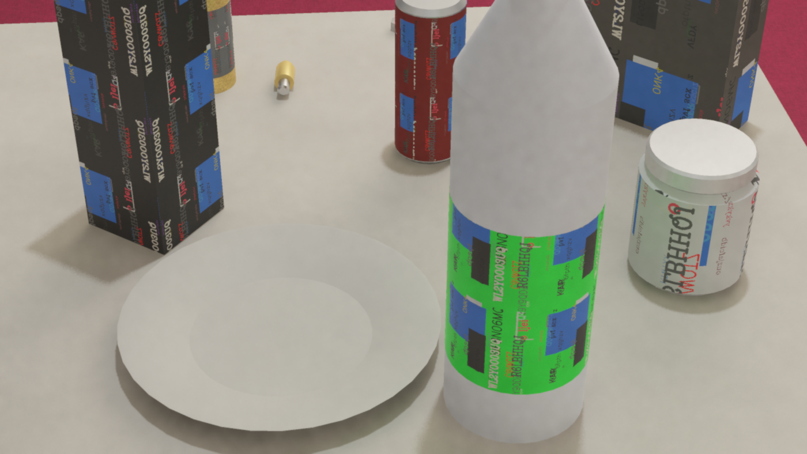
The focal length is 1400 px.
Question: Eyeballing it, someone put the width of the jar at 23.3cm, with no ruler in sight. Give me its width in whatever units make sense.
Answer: 7.8cm

